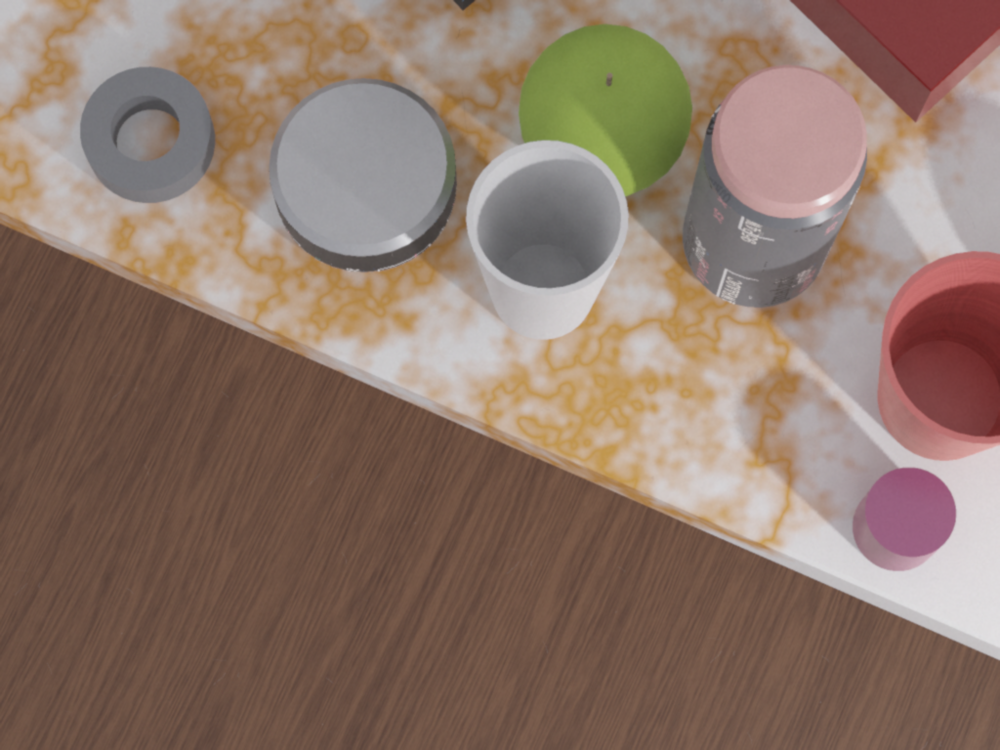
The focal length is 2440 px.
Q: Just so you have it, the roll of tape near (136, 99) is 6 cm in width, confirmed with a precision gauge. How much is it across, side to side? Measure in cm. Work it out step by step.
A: Actual size ≈ 6.0 cm, as given
There's nothing to calculate: the width is 6.0 cm.
